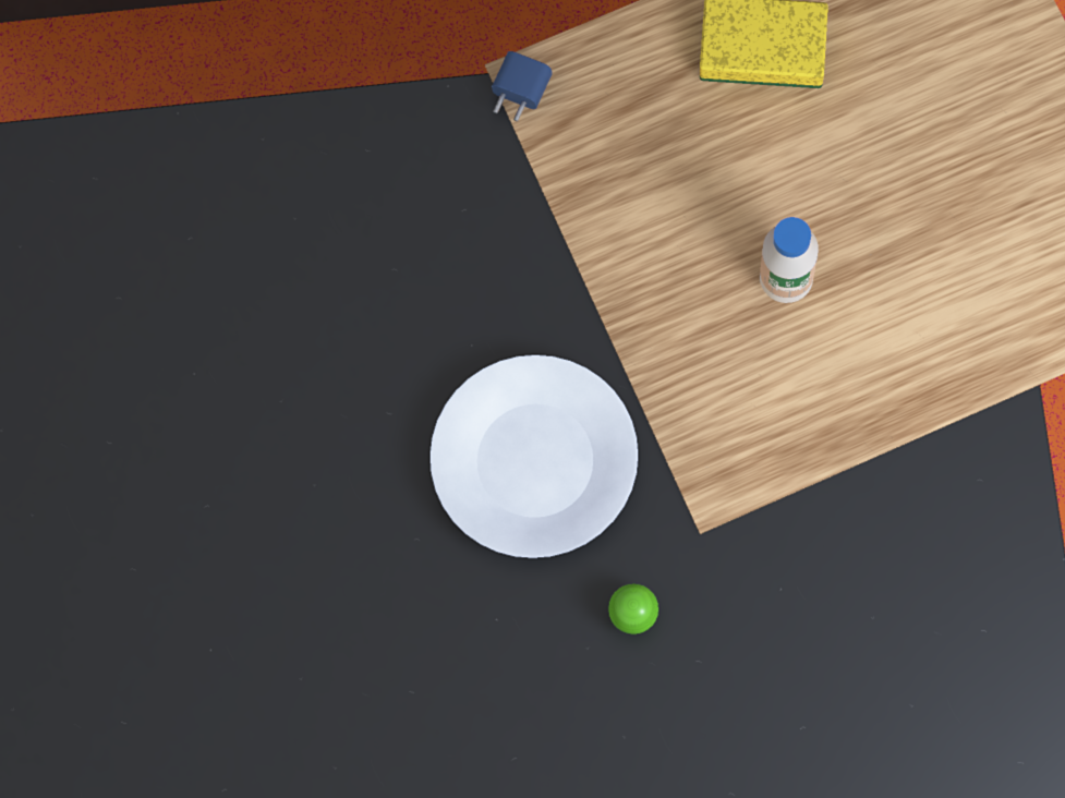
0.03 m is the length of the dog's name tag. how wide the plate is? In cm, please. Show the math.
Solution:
Distance ≈ 223.7 cm
Endpoints: (431, 456), (637, 456)
Size in the image = 637 - 431 = 206 px
Focal length ≈ 2750 px
Actual size = distance * size in the image / focal length = 223.7 * 206 / 2750 = 16.8 cm
